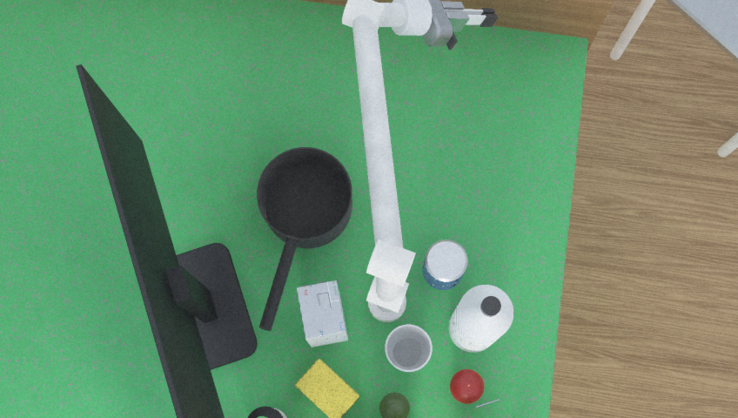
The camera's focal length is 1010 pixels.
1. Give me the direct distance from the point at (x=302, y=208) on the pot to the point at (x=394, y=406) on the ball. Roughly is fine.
40 centimeters
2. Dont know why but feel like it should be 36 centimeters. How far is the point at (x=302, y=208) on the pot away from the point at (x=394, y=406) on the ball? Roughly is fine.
40 centimeters
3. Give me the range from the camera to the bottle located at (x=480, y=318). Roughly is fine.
156 centimeters
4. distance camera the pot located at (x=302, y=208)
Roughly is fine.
188 centimeters
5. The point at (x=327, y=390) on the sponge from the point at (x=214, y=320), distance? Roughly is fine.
24 centimeters
